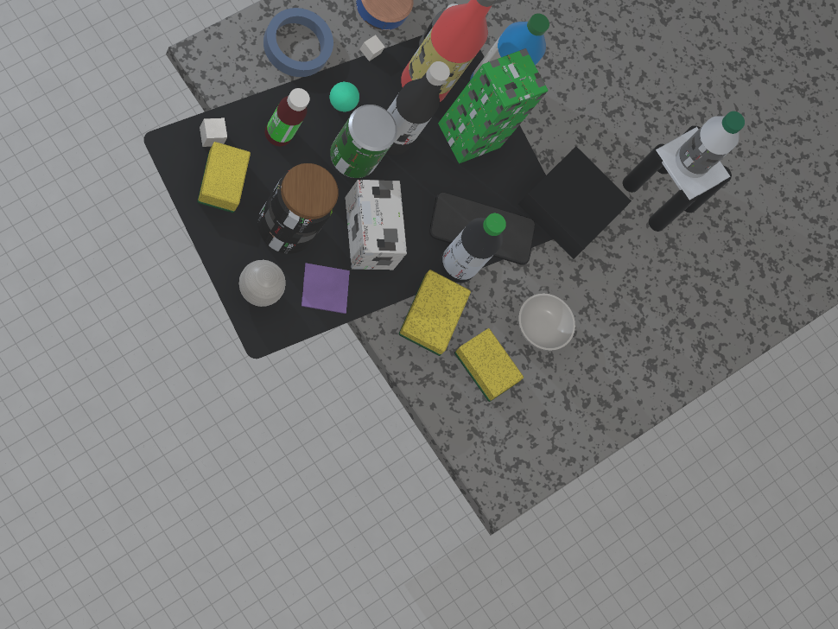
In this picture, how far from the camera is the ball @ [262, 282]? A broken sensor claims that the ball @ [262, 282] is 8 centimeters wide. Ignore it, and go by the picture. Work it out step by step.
True size ~ 6.4 cm
Edges: (239, 283), (284, 283)
Size in the image = 284 - 239 = 45 px
Focal length ~ 2110 px
Depth = focal length * true size / size in the image = 2110 * 6.4 / 45 = 300.1 cm
